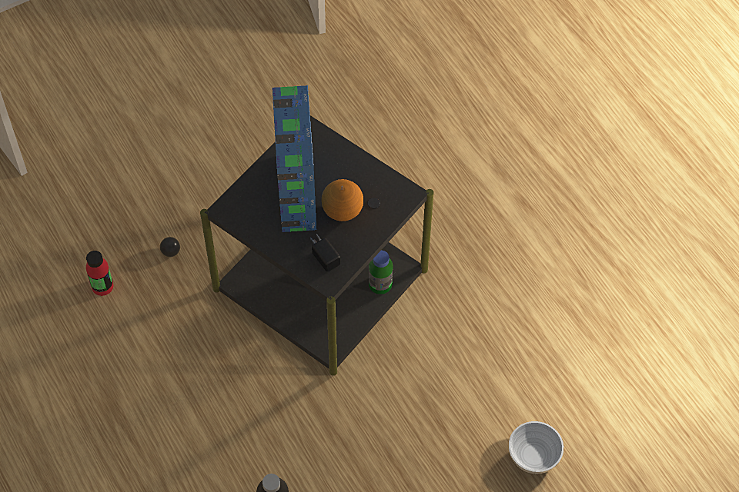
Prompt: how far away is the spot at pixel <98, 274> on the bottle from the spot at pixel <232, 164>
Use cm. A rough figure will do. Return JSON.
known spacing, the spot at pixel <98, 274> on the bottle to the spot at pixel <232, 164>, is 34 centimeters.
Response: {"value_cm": 34}

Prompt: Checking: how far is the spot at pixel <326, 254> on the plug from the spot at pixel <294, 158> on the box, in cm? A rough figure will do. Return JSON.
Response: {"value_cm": 17}

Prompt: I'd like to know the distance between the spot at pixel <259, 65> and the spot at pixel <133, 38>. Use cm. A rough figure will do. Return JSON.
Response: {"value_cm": 25}

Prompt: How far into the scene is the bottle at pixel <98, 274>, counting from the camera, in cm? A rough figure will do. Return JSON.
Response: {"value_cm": 248}

